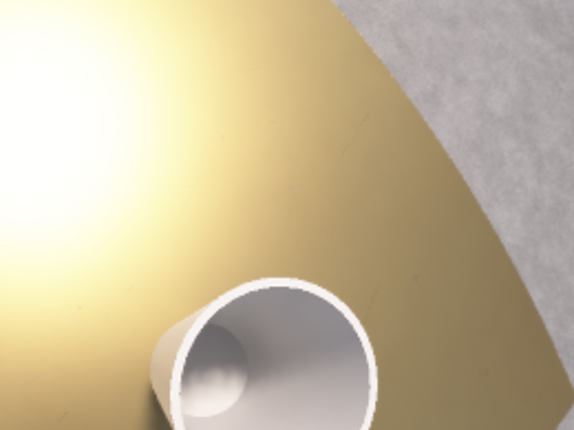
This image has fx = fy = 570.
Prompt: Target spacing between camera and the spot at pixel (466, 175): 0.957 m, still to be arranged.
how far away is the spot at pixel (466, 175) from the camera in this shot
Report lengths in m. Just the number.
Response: 1.24

